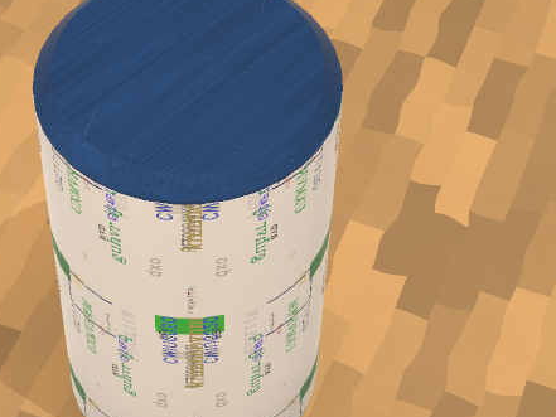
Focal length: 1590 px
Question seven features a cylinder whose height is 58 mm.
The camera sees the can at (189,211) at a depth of 320 mm.
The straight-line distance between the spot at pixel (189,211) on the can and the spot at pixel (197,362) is 58 mm.
